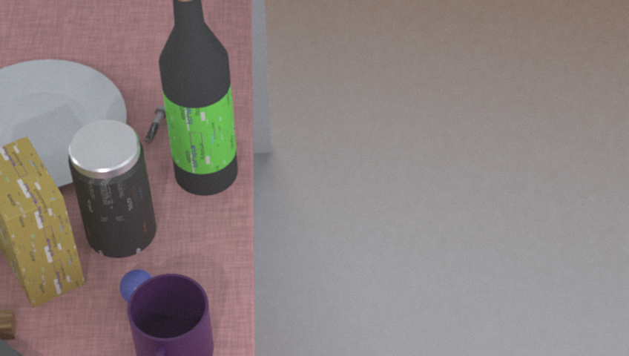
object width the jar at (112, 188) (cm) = 8
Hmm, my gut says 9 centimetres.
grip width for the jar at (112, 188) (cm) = 8
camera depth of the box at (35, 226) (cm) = 127
